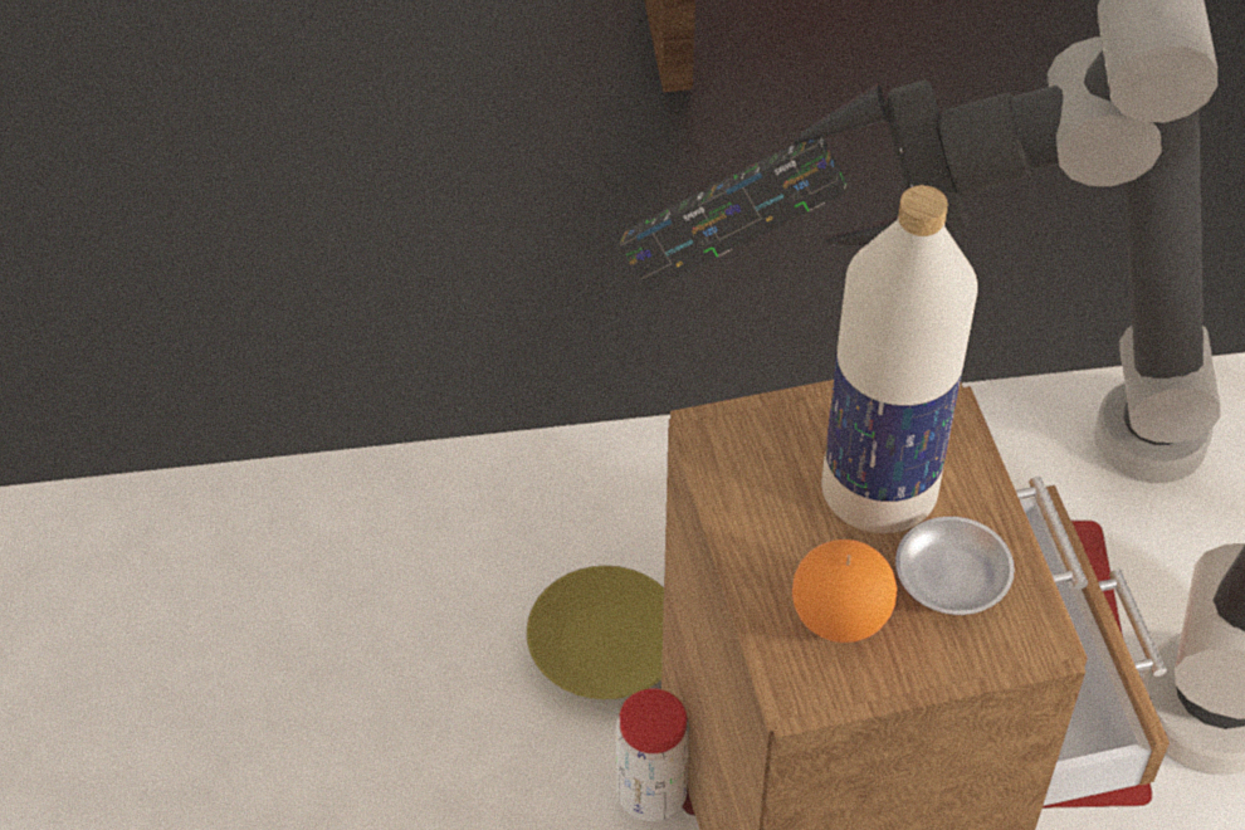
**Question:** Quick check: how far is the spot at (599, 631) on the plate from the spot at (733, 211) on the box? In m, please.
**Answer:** around 0.42 m

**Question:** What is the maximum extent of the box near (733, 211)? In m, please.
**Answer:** around 0.21 m

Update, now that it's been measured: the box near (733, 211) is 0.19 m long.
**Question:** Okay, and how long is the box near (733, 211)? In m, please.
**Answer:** 0.19 m

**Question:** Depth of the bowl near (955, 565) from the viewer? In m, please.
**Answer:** around 1.51 m

